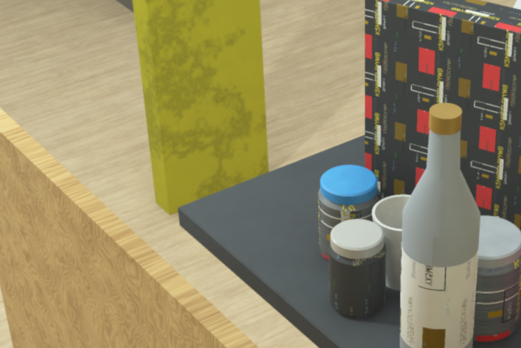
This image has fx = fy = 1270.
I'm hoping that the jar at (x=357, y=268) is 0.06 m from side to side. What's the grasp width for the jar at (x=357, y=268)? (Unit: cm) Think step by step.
Depth ≈ 135.9 cm
Edge pixels: (329, 268), (385, 268)
Apparent span = 385 - 329 = 56 px
Actual span = depth · apparent span / focal length = 135.9 · 56 / 1270 = 6.0 cm
